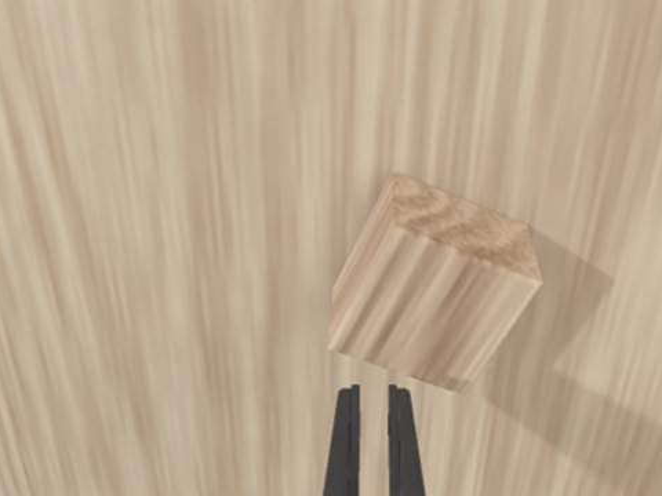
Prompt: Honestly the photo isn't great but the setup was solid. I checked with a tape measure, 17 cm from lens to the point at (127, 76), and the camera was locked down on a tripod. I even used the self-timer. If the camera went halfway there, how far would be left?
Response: 8.5 cm.

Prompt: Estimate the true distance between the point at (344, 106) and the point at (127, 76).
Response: 4.7 cm.

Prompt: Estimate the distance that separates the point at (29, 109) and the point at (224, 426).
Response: 10.2 cm.

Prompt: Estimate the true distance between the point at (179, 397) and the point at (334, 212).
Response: 7.5 cm.

